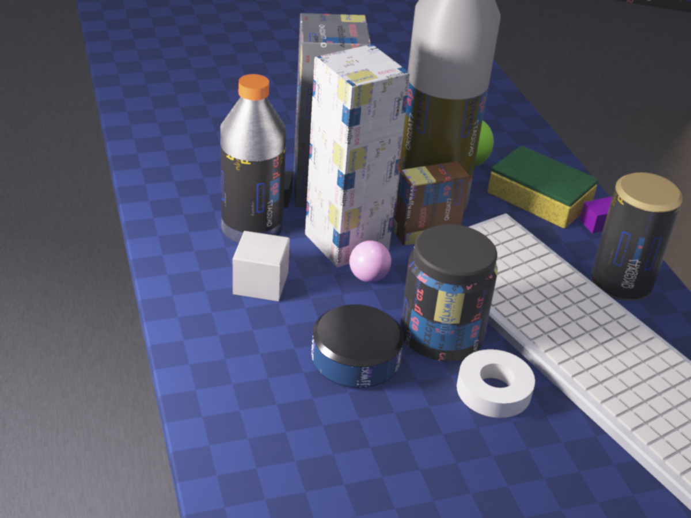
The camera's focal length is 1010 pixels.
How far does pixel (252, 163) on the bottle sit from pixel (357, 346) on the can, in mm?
229
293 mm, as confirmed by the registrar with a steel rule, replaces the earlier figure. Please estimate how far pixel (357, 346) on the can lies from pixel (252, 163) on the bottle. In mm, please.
293
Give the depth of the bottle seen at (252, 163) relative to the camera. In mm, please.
1305
